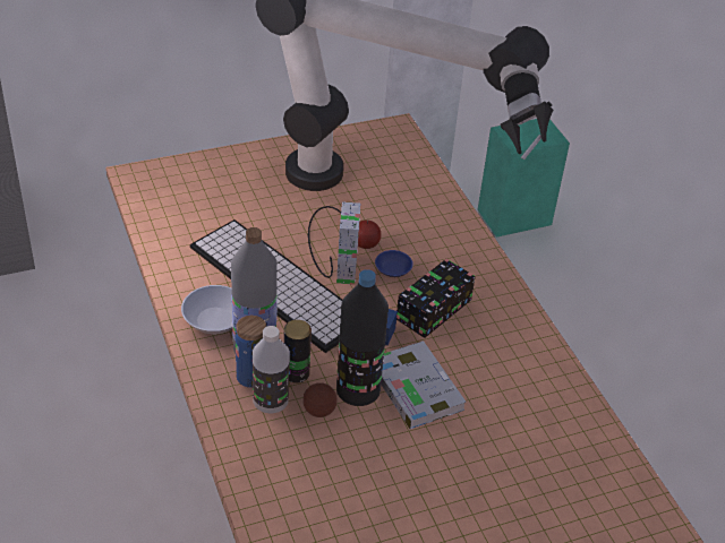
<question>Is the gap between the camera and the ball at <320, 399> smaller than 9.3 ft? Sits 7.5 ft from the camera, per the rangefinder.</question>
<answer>yes</answer>
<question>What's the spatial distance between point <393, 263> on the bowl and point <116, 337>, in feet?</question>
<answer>4.3 ft</answer>
